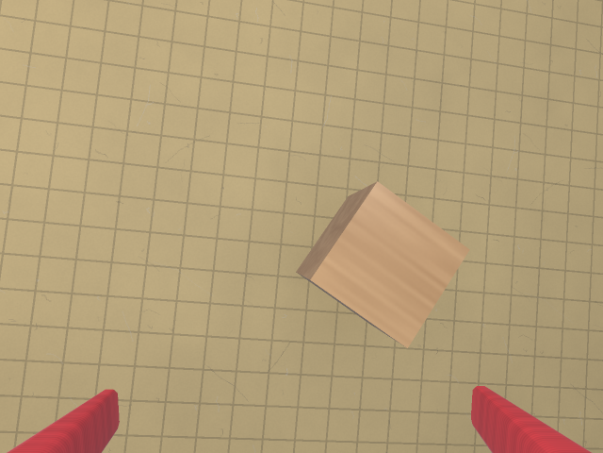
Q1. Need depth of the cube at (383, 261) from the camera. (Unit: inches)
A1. around 5.4 inches

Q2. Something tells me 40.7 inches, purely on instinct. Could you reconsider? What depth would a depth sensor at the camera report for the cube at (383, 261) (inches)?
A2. around 5.4 inches

